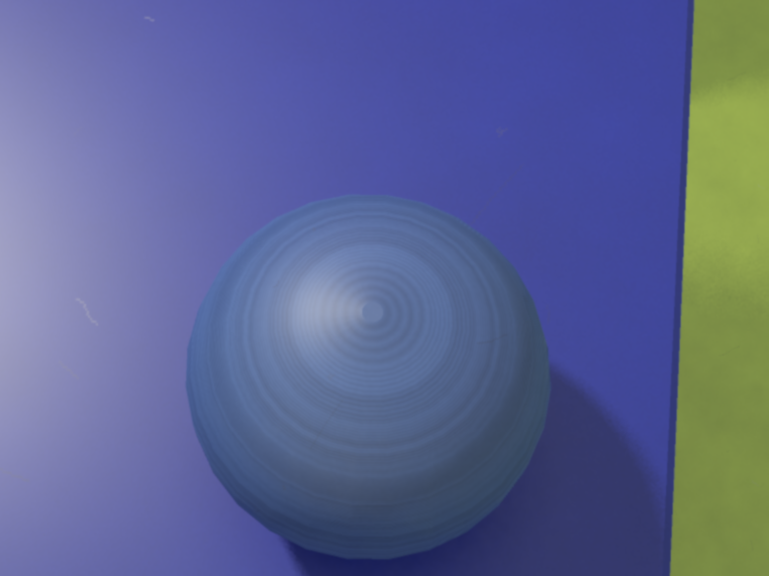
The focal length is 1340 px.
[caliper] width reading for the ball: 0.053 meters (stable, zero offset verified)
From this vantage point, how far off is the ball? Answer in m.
0.179 meters.
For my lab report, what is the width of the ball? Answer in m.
0.053 meters.
